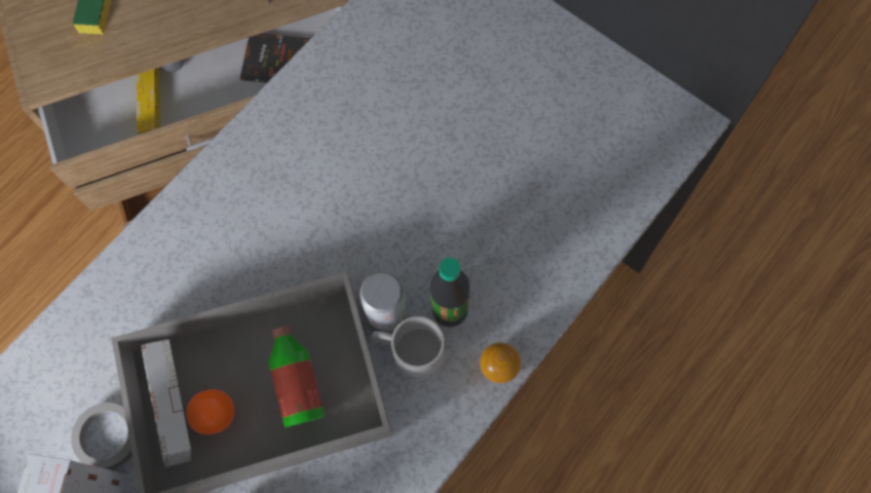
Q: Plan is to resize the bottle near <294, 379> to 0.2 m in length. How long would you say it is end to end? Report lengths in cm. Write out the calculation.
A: Distance ≈ 139.7 cm
Opposite edges: (281, 328), (304, 421)
Size in pixels = sqrt((304 - 281)^2 + (421 - 328)^2) = 96 px
Focal length ≈ 910 px
Real size = distance * size in pixels / focal length = 139.7 * 96 / 910 = 14.7 cm
